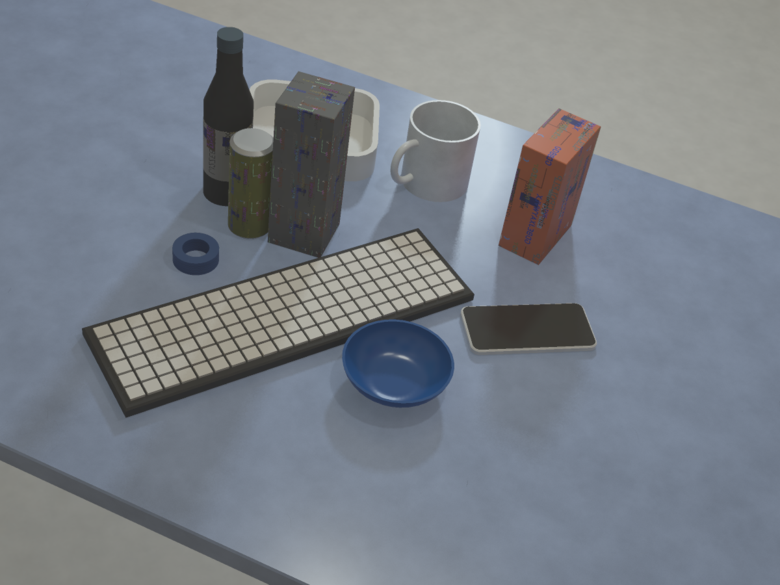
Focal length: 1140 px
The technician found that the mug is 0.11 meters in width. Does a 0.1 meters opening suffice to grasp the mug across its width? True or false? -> False
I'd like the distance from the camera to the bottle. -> Approximately 1.57 meters
